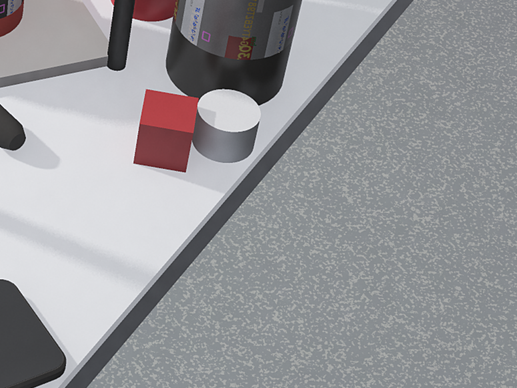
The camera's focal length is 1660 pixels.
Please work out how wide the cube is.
Around 3.1cm, I'd say.
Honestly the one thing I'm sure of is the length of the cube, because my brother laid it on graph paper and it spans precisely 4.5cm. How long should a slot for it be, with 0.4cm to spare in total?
Going by the figure you gave, it's 4.9cm.
